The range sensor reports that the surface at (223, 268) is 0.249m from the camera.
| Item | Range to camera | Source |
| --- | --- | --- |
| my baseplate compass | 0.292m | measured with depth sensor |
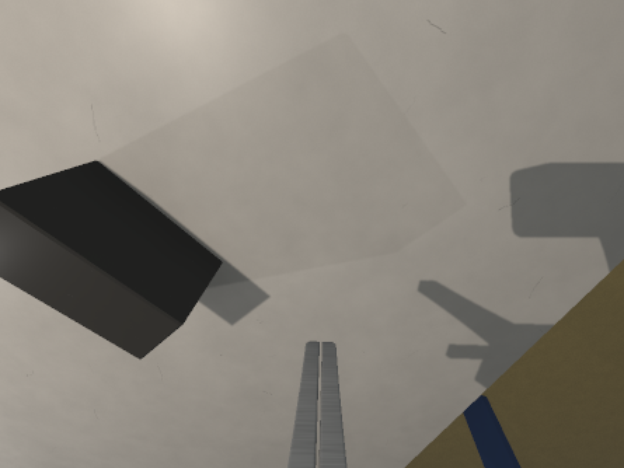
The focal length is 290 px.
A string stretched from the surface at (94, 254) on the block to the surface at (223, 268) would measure 0.095m.
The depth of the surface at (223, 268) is 0.249m.
